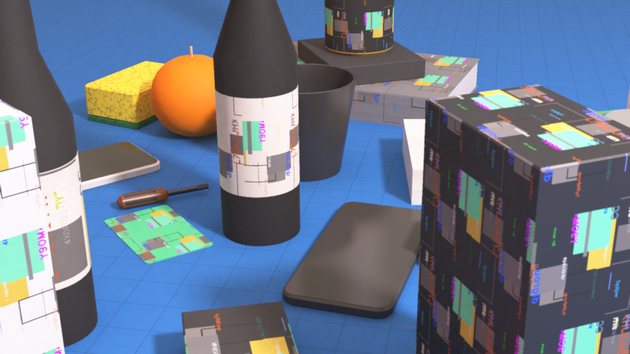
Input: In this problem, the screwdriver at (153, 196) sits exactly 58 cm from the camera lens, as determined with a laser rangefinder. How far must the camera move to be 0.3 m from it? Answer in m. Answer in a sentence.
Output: That comes to 0.28 m.
